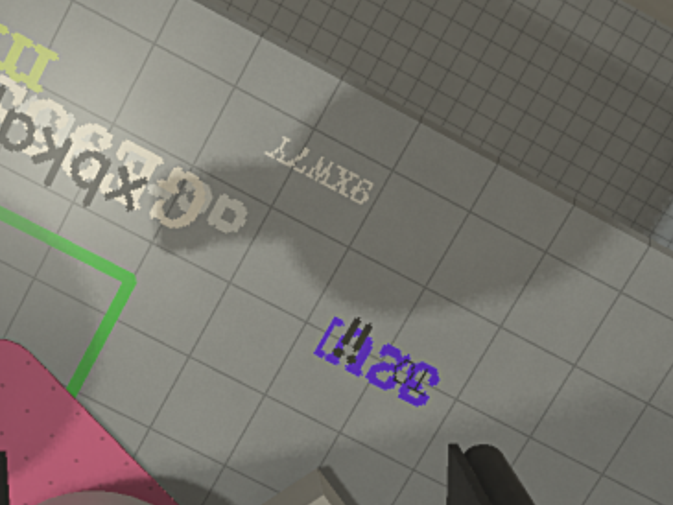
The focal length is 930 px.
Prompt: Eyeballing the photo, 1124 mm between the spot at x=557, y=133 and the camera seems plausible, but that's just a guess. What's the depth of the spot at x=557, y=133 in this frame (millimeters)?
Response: 1246 mm

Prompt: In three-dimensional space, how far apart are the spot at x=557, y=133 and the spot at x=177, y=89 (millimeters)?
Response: 1050 mm

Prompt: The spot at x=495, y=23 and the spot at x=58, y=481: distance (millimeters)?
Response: 1033 mm

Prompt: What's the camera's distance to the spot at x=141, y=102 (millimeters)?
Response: 254 mm

